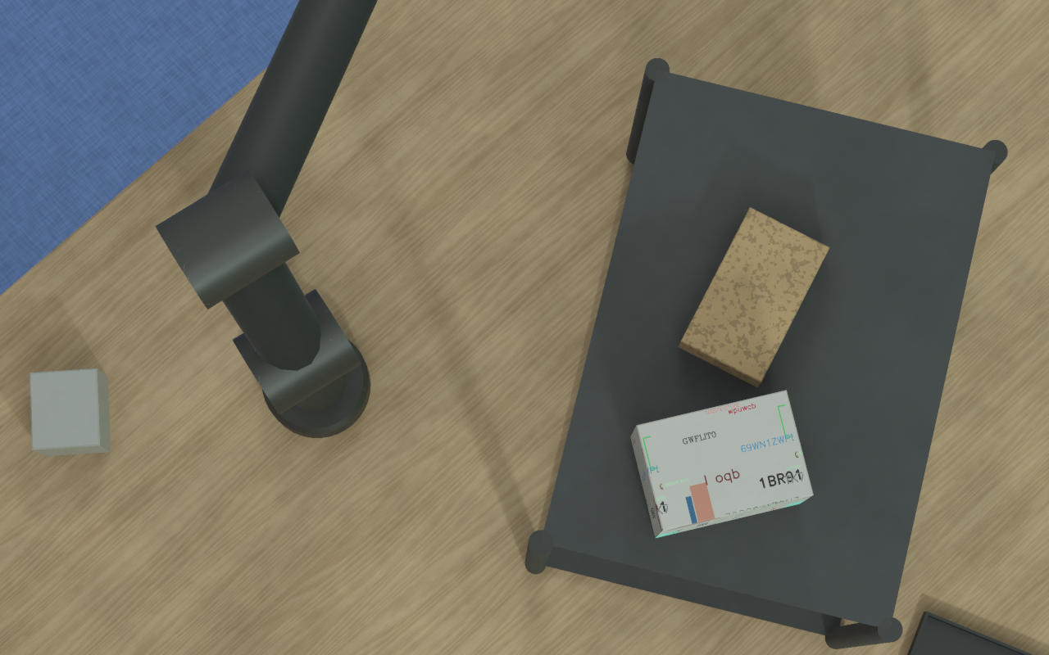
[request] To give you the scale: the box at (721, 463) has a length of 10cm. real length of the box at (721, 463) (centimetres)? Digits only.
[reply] 10
